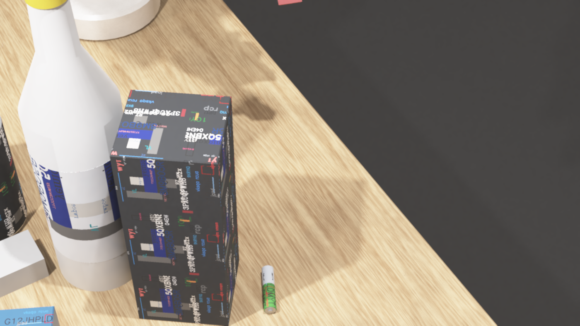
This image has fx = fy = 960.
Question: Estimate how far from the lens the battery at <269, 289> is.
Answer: about 81.8 centimeters

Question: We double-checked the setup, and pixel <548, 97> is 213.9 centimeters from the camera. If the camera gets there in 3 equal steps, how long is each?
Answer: 71.3 centimeters

